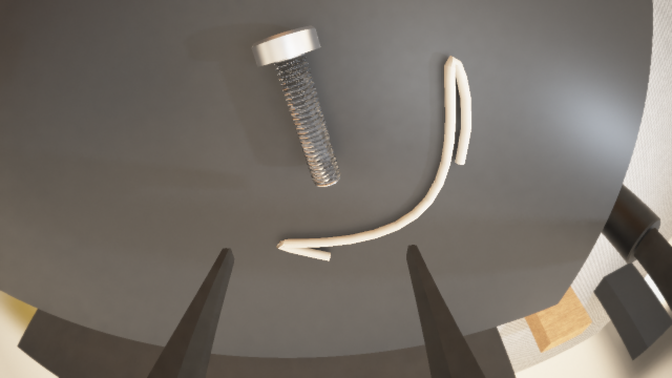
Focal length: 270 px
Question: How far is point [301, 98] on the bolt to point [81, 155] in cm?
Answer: 19.1

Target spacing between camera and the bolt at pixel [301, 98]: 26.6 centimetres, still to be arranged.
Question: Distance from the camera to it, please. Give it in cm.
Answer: 12

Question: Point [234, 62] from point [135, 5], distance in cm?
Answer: 7.7

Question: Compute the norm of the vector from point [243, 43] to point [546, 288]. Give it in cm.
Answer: 39.9

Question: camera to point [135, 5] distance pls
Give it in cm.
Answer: 10.1

